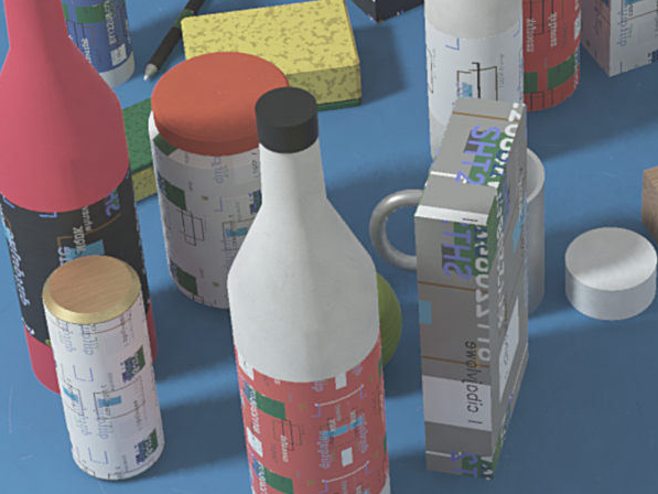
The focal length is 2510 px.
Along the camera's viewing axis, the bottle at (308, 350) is 126 centimeters out.
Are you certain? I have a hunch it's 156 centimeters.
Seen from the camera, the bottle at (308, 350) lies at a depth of 126 centimeters.
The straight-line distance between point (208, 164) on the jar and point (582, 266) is 24 centimeters.
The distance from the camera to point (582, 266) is 150 centimeters.
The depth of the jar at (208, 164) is 144 centimeters.
